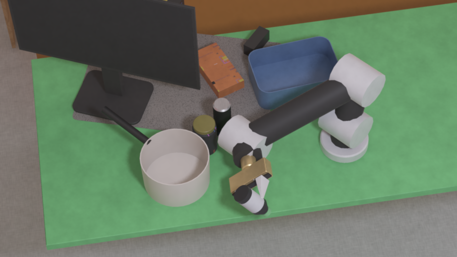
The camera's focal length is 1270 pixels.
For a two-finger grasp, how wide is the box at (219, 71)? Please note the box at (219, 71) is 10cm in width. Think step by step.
Real size = 10.0 cm (as stated)
No estimate is needed, so the answer is 10.0 cm.
